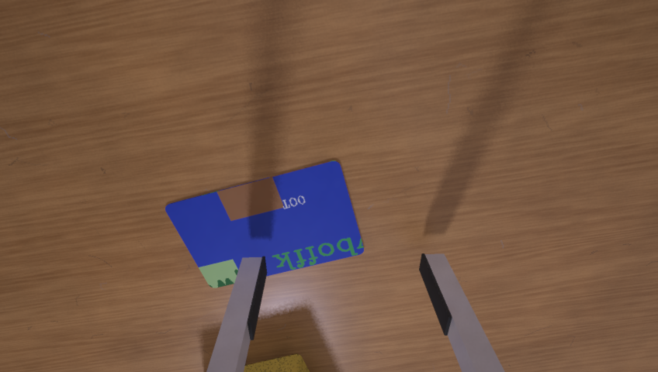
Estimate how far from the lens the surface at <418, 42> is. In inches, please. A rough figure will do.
5 inches.
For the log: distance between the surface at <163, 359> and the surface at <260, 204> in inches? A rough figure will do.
5 inches.
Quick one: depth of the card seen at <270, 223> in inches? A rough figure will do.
6 inches.
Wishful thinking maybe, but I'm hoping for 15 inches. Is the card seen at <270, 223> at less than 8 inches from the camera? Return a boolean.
True
